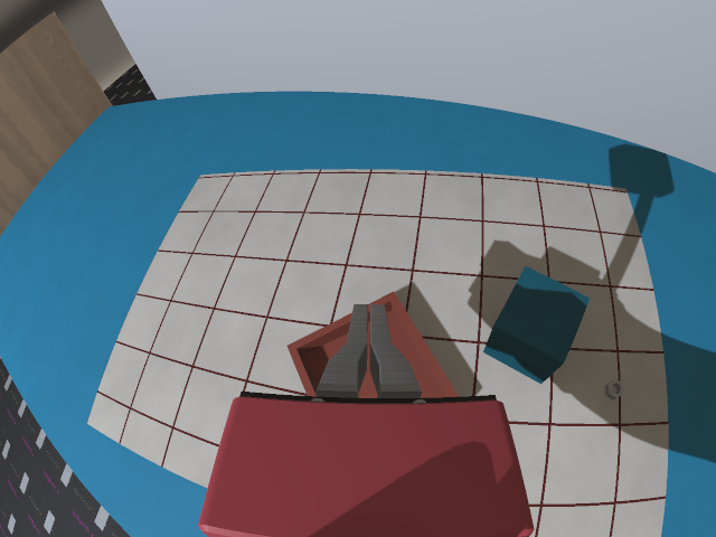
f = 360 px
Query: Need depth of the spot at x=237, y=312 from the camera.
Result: 30.9 centimeters
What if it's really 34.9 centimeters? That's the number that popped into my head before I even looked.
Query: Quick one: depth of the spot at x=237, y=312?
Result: 30.9 centimeters
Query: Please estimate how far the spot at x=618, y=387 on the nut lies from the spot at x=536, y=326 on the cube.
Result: 9.7 centimeters
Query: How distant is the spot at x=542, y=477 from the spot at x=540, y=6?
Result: 55.2 centimeters
